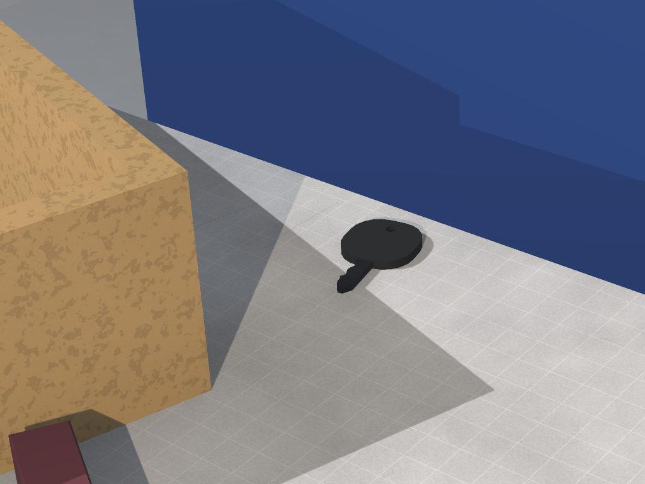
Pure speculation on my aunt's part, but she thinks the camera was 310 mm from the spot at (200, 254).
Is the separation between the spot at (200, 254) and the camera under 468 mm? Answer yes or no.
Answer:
no
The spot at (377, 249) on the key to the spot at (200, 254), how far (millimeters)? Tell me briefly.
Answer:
I get 61 mm.
